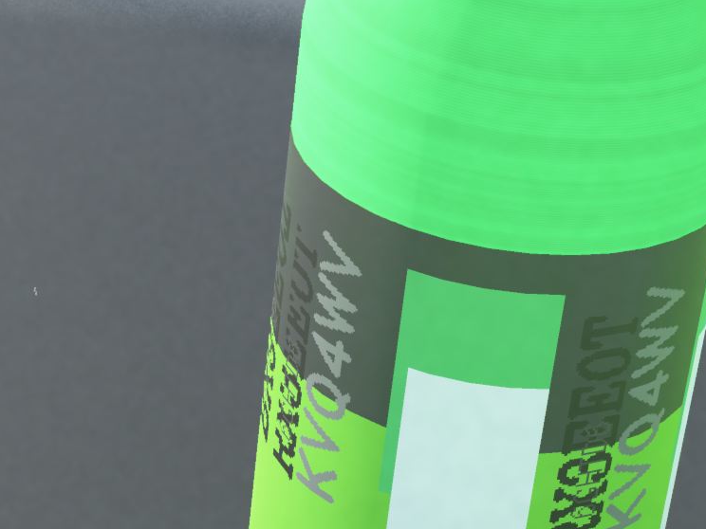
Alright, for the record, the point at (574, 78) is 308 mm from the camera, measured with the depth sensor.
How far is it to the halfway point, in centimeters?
15.4 cm
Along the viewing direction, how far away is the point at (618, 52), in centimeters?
30.9 cm
